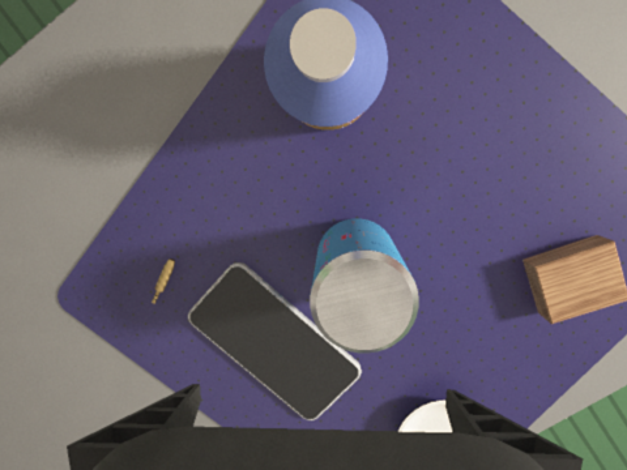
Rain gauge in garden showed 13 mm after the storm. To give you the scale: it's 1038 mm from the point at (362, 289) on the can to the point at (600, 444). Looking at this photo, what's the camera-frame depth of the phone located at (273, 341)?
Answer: 363 mm
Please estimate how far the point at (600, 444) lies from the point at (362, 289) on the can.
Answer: 1038 mm
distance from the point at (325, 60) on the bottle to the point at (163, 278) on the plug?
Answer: 234 mm
